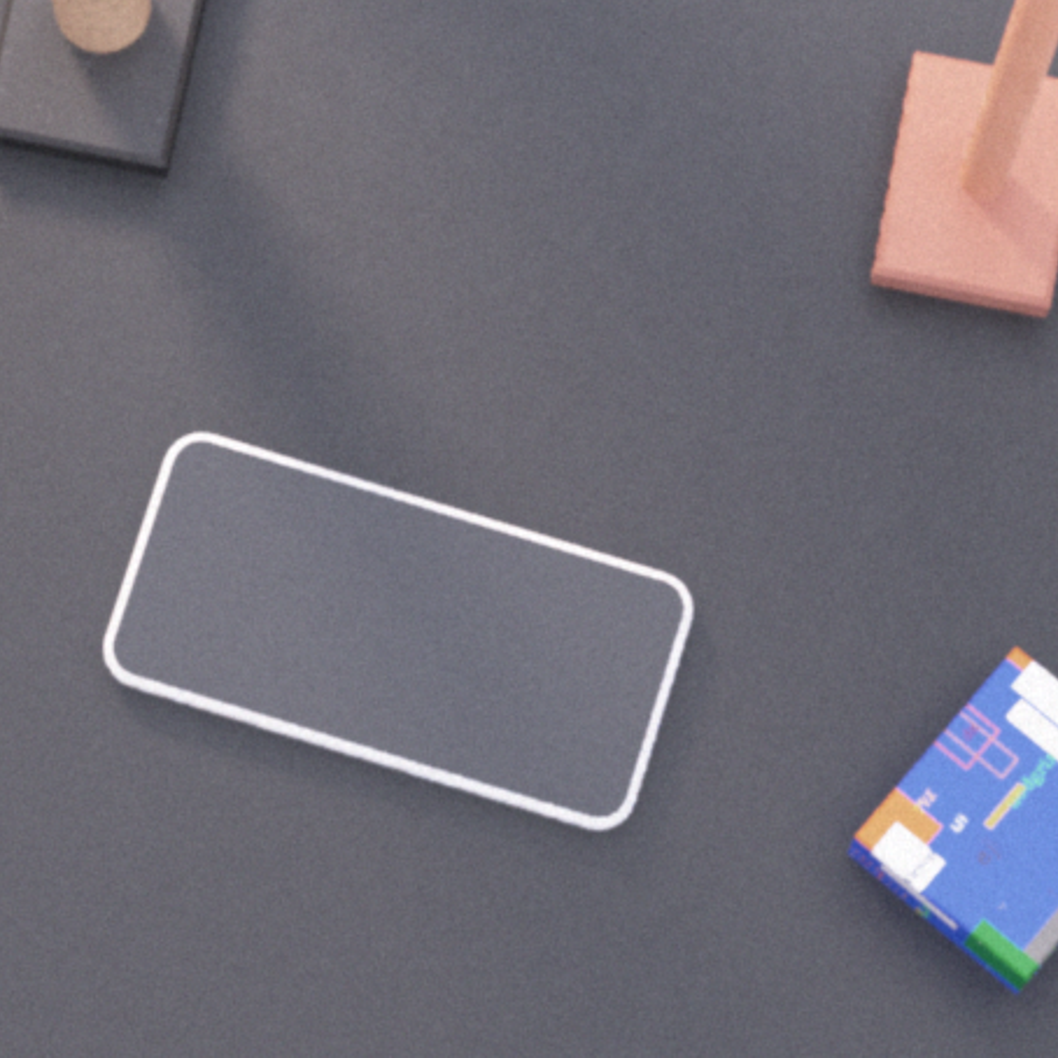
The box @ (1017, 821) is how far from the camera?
1.54 m
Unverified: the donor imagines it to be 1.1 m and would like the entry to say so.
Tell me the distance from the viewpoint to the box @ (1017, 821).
1.54 m
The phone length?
0.16 m
